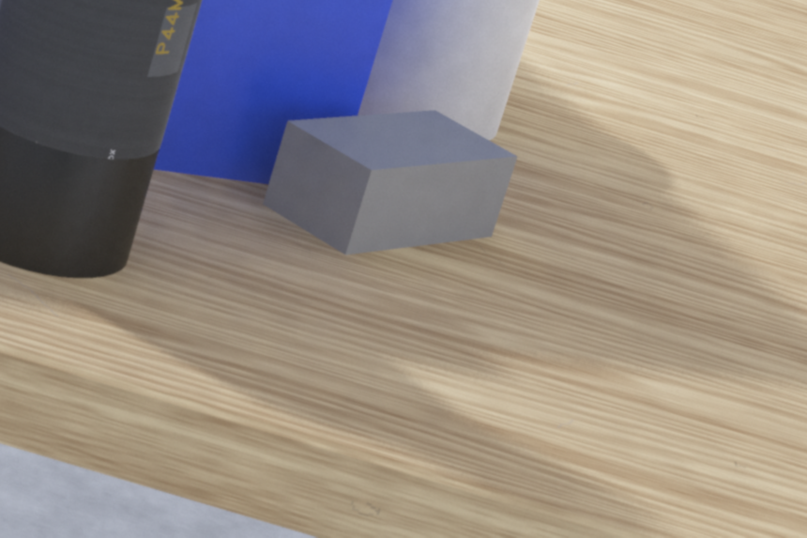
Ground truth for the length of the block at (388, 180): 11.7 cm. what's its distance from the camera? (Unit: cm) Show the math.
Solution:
Actual size ~ 11.7 cm (given)
Opposite edges: (266, 191), (512, 173)
Size in the image = sqrt((512 - 266)**2 + (191 - 173)**2) = 247 px
Focal length ~ 3130 px
Distance = focal length * actual size / size in the image = 3130 * 11.7 / 247 = 148.3 cm
